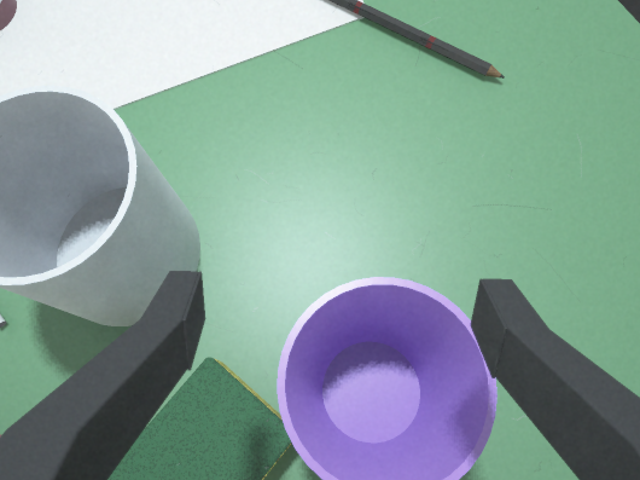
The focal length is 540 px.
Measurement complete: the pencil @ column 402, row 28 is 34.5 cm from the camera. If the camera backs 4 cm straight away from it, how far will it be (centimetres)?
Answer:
38.5
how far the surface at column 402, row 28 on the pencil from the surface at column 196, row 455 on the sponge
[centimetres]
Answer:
27.7
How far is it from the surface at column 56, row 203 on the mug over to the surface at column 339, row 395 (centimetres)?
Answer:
19
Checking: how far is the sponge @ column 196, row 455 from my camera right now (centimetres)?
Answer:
25.4
